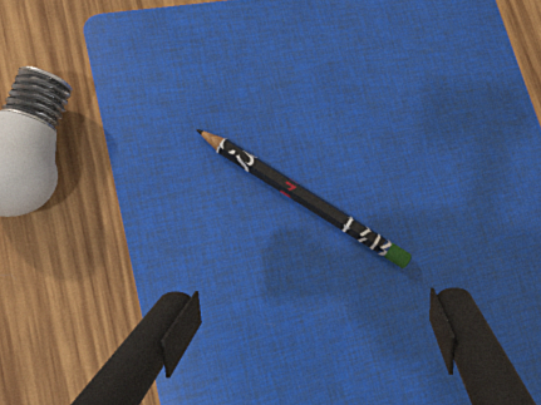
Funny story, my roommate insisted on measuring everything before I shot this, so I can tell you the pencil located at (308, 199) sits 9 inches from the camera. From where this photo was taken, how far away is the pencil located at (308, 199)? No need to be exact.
9 inches.

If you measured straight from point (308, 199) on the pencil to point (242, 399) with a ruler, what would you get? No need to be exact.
About 4 inches.

